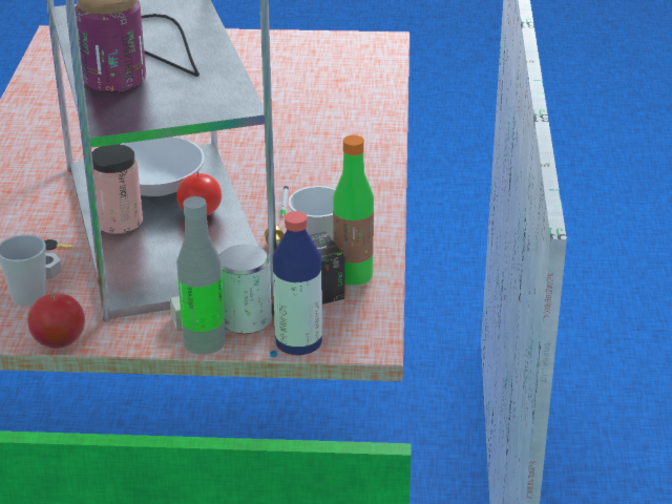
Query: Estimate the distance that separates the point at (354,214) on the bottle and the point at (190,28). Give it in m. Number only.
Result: 0.4
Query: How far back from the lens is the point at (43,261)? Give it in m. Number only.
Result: 2.05
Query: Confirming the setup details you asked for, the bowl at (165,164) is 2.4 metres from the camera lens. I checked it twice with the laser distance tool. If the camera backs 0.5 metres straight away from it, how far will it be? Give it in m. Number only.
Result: 2.9
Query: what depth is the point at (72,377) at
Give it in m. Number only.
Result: 3.23
